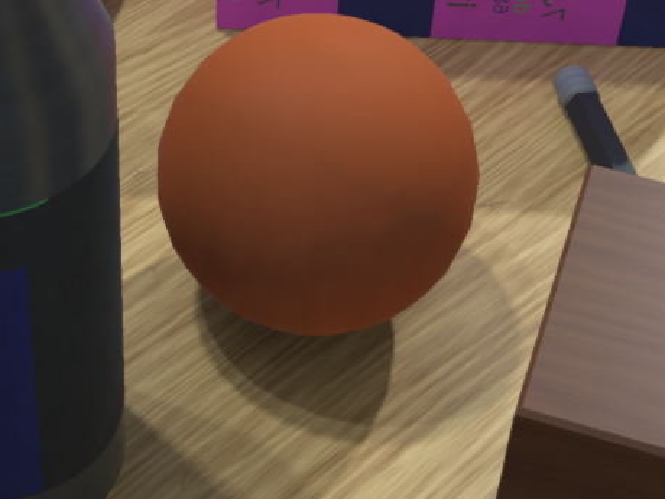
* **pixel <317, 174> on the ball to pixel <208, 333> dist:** 2.4 in.
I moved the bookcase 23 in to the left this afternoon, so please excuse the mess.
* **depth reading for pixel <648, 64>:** 17.3 in.
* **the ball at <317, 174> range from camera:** 12.6 in.
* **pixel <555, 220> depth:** 15.6 in.
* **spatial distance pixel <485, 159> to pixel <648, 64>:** 2.3 in.
